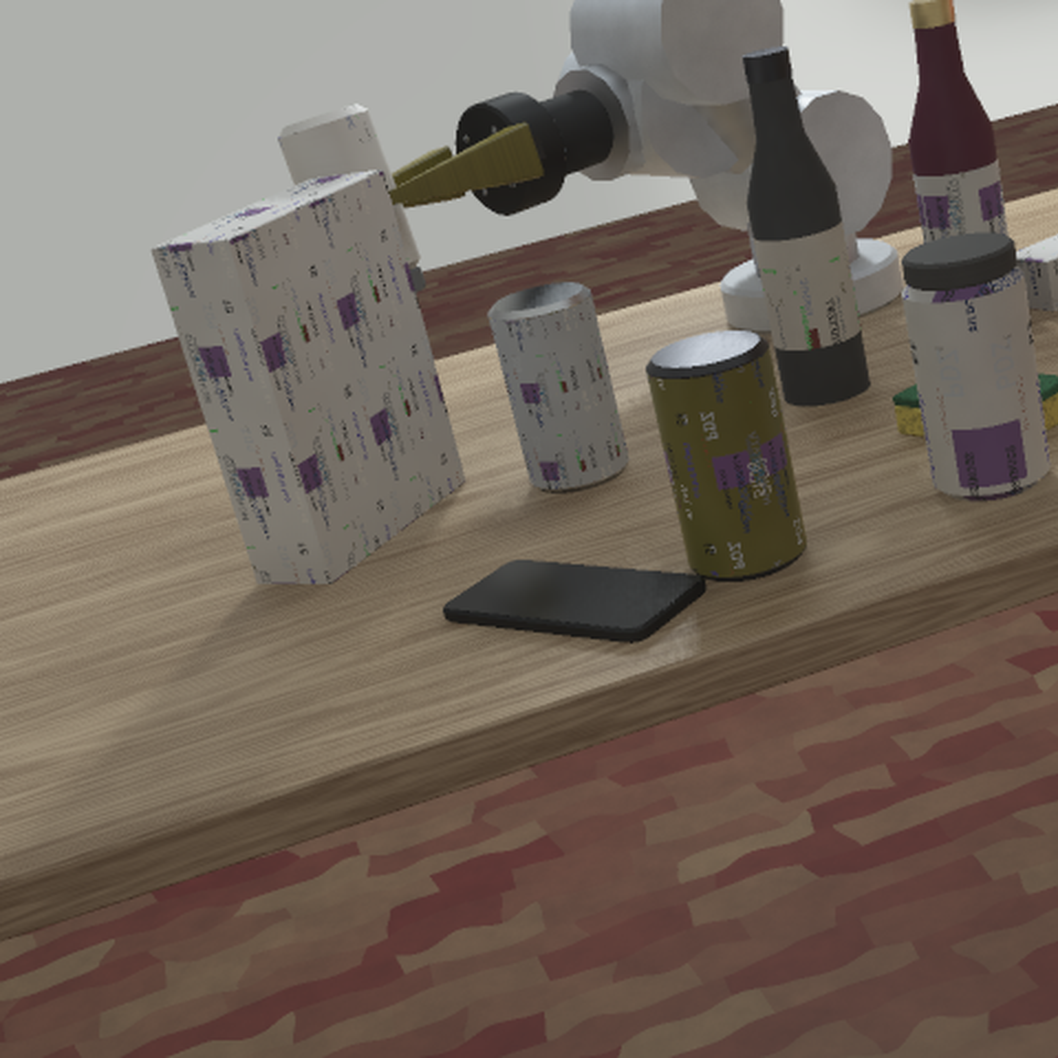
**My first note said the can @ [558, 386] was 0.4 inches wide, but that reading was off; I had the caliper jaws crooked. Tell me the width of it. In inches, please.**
2.6 inches

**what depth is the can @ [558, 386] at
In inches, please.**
44 inches

